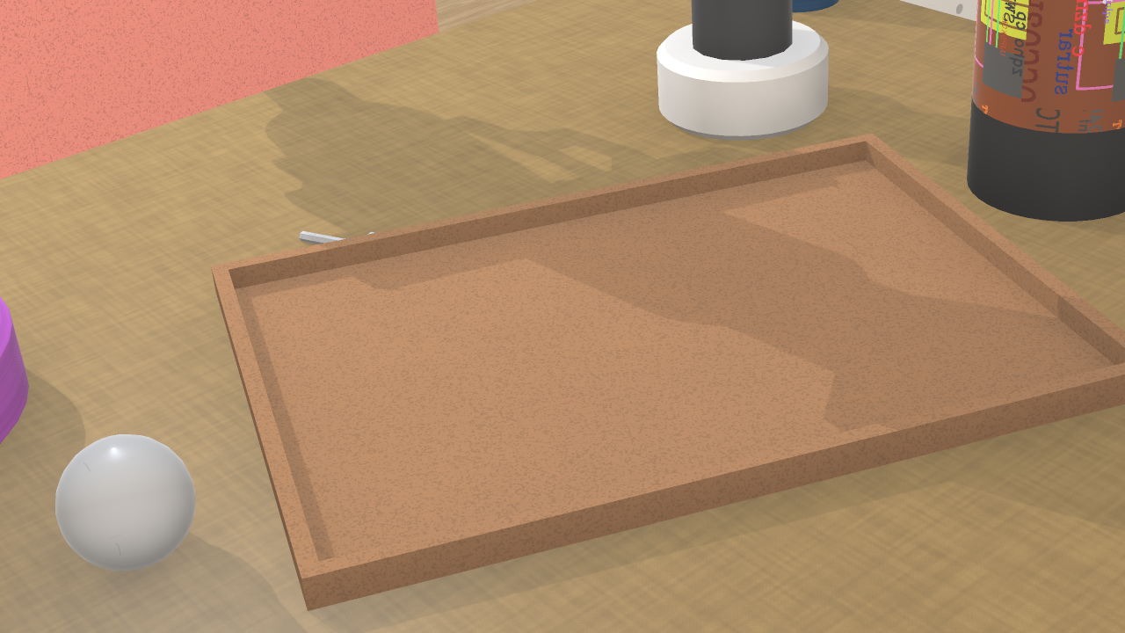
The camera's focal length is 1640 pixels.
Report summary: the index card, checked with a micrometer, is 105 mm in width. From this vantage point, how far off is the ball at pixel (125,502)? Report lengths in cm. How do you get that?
Physical span ≈ 4.2 cm
Edges: (55, 502), (194, 502)
Span in the image = 194 - 55 = 139 px
Depth = focal length * physical span / span in the image = 1640 * 4.2 / 139 = 49.6 cm
